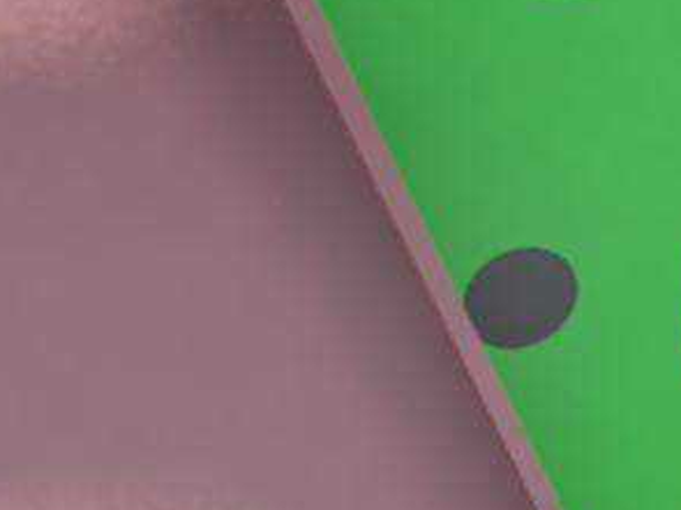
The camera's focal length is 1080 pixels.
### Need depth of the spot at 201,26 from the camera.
4.3 in or so.

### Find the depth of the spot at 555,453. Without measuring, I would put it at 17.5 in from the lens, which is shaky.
Depth: 5.9 in.

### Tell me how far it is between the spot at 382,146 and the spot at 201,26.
They're about 0.9 in apart.

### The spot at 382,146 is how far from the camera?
Around 4.1 in.

